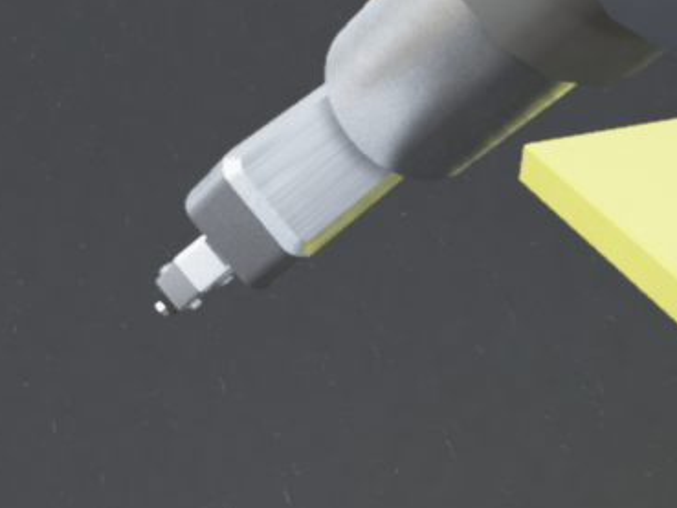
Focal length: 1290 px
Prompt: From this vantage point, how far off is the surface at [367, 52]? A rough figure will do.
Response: 35 cm

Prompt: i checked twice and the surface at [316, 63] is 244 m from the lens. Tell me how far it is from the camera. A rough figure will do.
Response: 244 m can't be right. It looks like about 244 cm.

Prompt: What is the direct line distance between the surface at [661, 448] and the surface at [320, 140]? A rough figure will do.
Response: 128 cm

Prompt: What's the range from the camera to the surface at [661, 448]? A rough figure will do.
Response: 155 cm

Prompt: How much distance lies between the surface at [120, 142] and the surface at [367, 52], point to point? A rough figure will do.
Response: 183 cm

